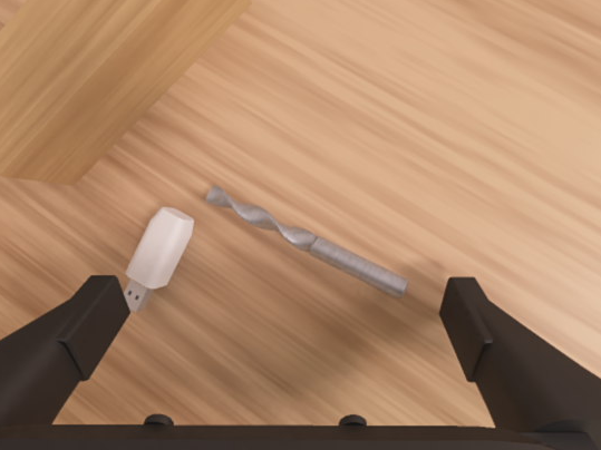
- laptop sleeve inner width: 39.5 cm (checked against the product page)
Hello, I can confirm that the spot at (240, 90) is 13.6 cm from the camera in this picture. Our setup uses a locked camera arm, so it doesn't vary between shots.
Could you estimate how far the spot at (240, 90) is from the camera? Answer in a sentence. I'll go with the given 13.6 cm.
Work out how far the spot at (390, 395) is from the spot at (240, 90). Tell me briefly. Straight line: 13.1 cm.
